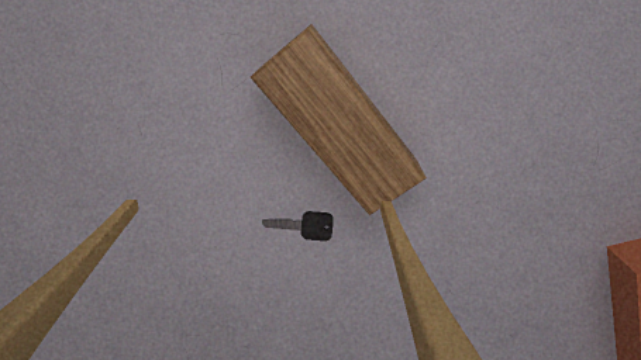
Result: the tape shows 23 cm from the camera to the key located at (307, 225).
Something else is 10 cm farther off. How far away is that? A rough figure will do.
33 cm.
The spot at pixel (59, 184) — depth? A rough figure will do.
23 cm.
